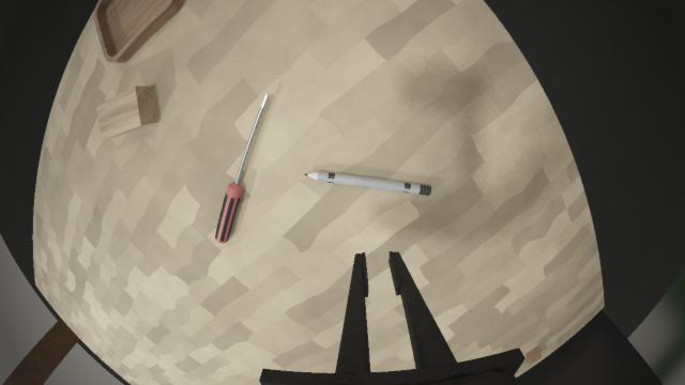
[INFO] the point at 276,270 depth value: 229 mm
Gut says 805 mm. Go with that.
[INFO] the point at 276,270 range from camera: 229 mm
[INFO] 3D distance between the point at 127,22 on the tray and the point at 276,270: 277 mm
